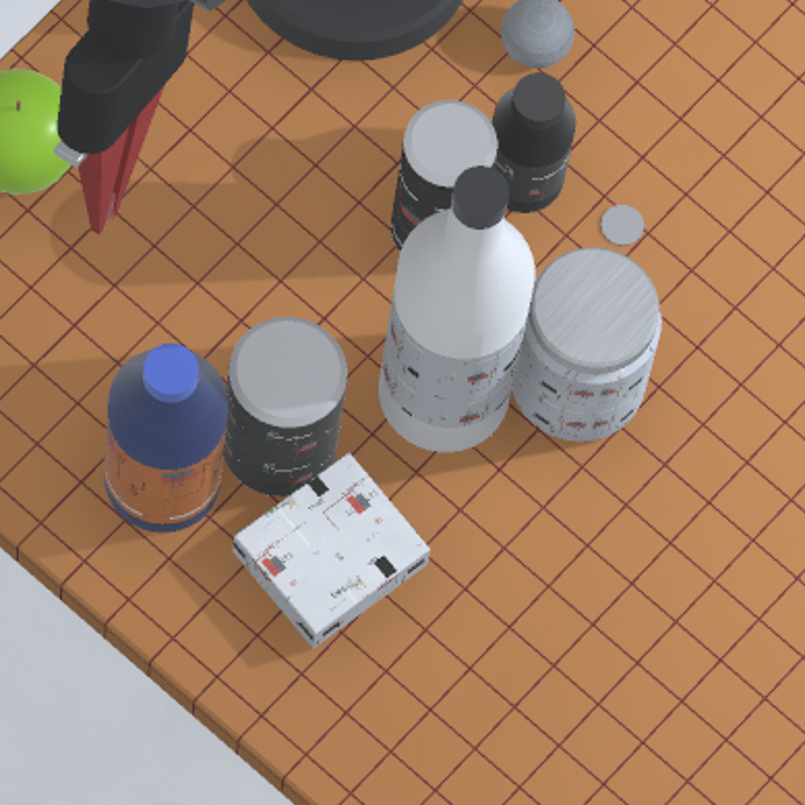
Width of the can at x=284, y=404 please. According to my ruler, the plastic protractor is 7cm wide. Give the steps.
Depth ~ 372.8 cm
Edge pixels: (228, 398), (339, 414)
Span in the image = sqrt((339 - 228)**2 + (414 - 398)**2) = 112 px
Focal length ~ 6690 px
Real span = depth * span in the image / focal length = 372.8 * 112 / 6690 = 6.2 cm
